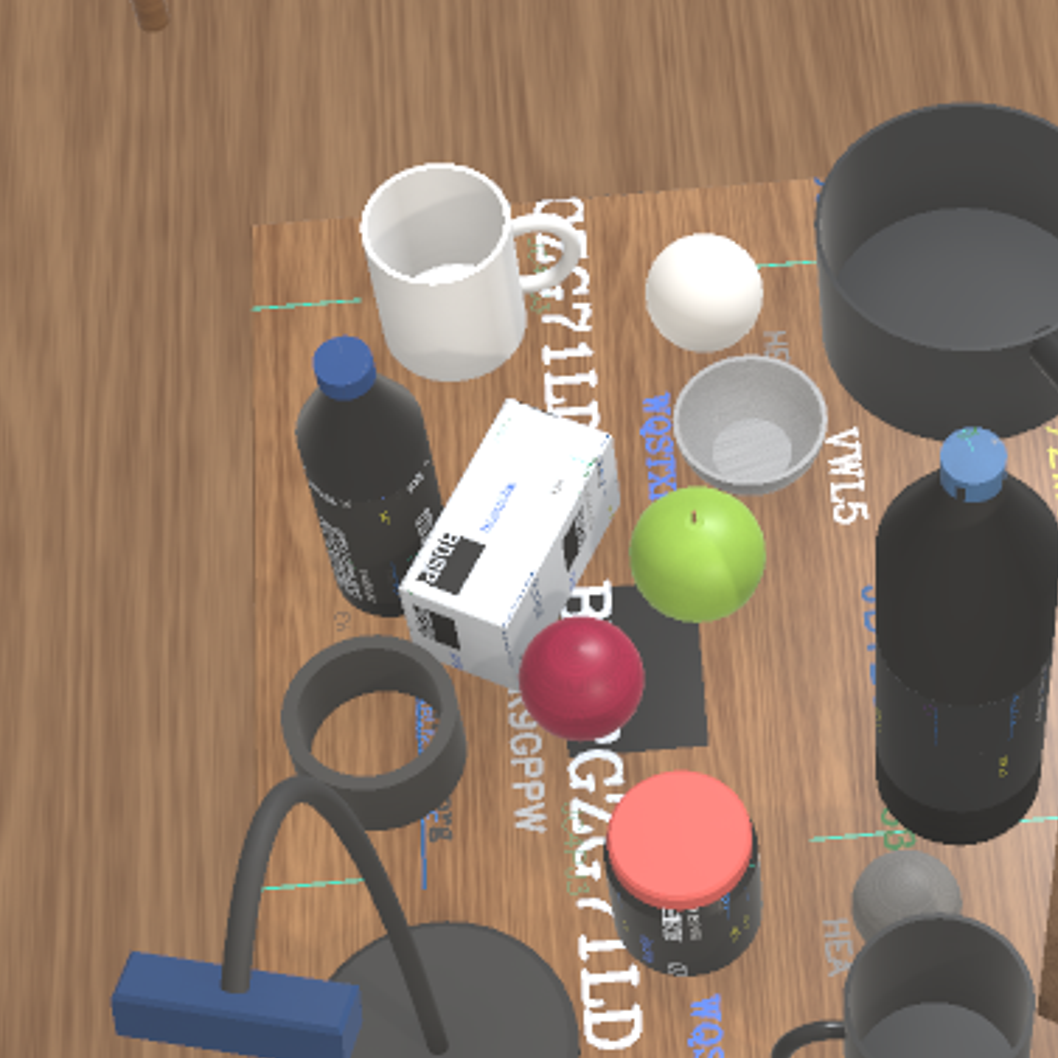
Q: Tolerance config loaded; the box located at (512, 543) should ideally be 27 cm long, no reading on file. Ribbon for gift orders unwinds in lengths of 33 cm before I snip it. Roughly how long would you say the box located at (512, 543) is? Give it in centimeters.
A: 15
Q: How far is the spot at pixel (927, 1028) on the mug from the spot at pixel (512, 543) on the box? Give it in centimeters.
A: 34
